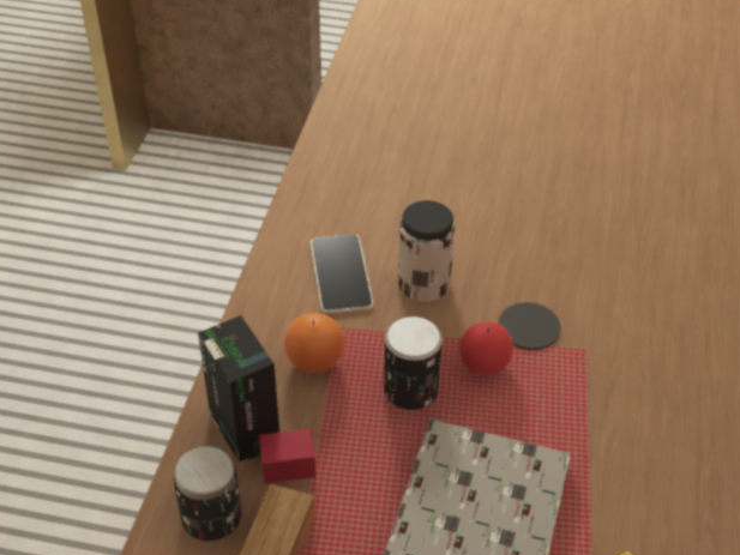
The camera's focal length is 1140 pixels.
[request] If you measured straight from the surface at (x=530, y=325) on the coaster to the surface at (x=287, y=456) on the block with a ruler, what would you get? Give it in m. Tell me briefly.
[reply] Looks like 0.42 meters.
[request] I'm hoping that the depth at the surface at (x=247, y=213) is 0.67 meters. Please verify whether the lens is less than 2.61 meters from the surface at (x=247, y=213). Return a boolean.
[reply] False
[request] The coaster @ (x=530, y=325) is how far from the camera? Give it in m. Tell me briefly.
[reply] Somewhere near 1.62 meters.
